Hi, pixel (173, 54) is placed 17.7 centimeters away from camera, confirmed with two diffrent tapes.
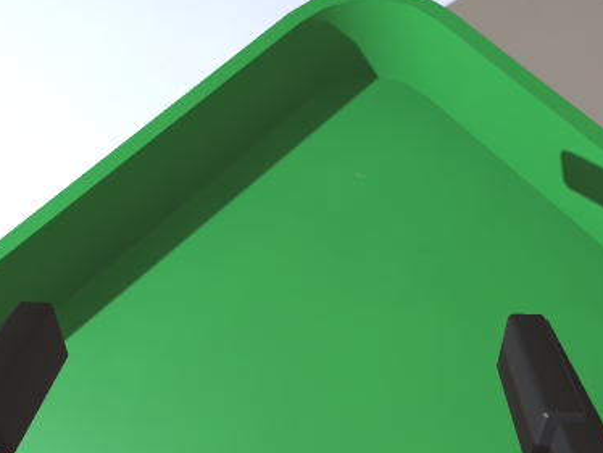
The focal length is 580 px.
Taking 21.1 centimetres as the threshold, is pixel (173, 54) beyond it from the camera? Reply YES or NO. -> NO
